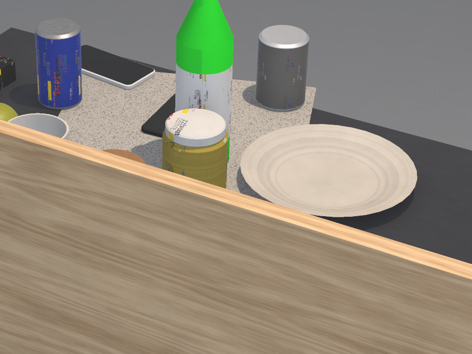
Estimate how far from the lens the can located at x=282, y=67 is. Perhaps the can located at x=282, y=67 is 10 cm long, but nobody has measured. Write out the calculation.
Actual size ~ 12.7 cm
Edges: (278, 111), (284, 25)
Size in pixels = sqrt((284 - 278)**2 + (111 - 25)**2) = 86 px
Focal length ~ 1280 px
Distance = focal length * actual size / size in pixels = 1280 * 12.7 / 86 = 189.0 cm
